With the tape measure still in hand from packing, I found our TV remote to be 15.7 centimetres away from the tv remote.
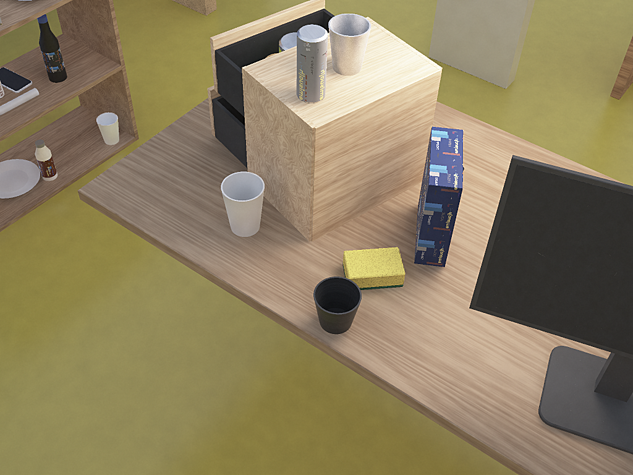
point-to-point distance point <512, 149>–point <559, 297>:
66.1 centimetres.
